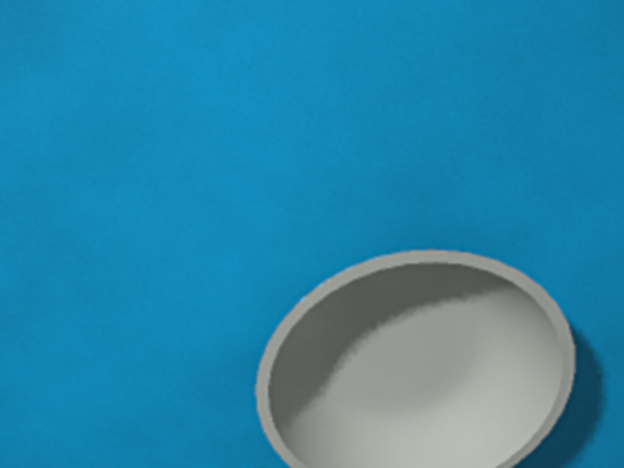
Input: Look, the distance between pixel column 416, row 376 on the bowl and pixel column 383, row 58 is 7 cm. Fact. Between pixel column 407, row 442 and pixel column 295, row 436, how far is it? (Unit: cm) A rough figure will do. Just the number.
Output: 3
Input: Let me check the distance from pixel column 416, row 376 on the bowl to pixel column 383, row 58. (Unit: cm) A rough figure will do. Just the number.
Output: 7
